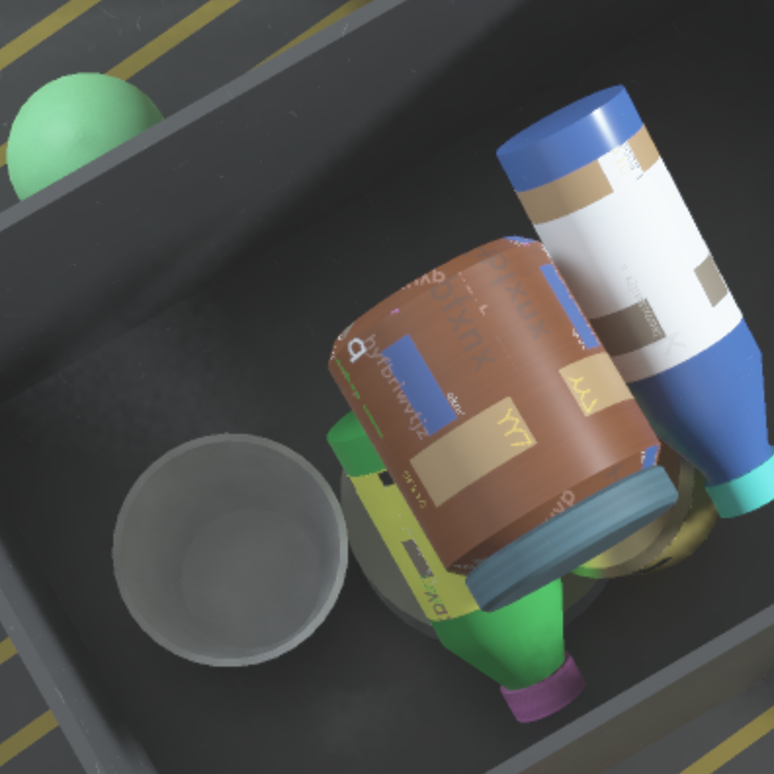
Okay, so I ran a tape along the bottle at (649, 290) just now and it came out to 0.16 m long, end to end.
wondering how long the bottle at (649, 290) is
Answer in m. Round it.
0.16 m.

